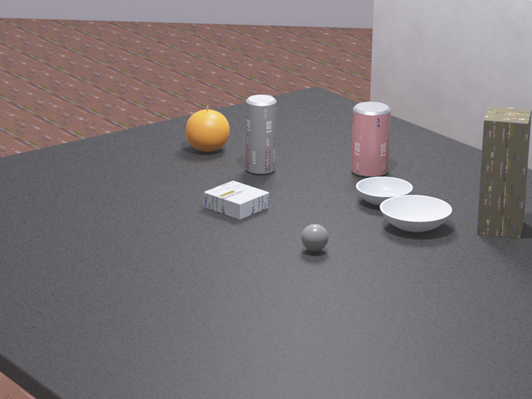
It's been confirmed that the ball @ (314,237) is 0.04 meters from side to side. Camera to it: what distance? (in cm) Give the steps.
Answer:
Physical size ~ 4.0 cm (from the question)
Opposite edges: (301, 237), (328, 237)
Size in pixels = 328 - 301 = 27 px
Focal length ~ 1670 px
Depth = focal length * physical size / size in pixels = 1670 * 4.0 / 27 = 247.4 cm
